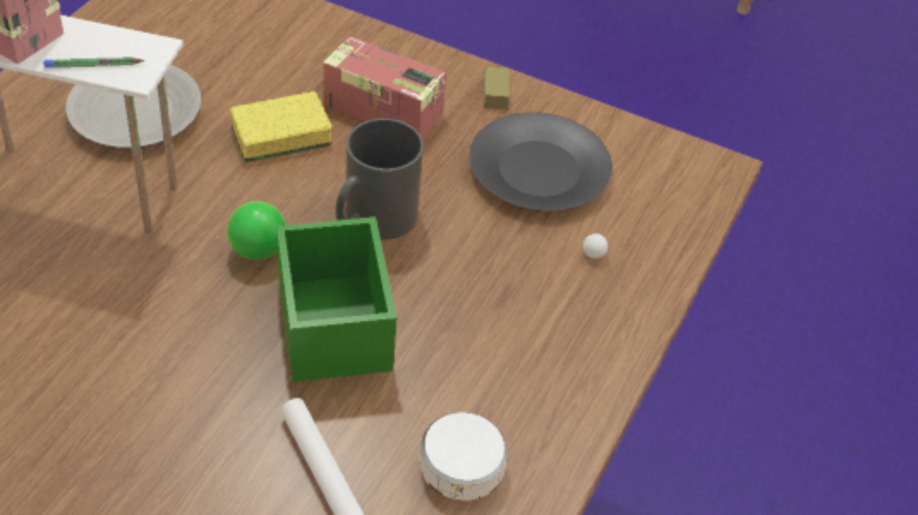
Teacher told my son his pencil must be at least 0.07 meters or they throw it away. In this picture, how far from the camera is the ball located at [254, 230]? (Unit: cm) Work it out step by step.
Physical span ≈ 5.4 cm
Endpoints: (228, 223), (275, 235)
Span in pixels = sqrt((275 - 228)^2 + (235 - 223)^2) = 49 px
Focal length ≈ 1260 px
Distance = focal length * physical span / span in pixels = 1260 * 5.4 / 49 = 138.9 cm
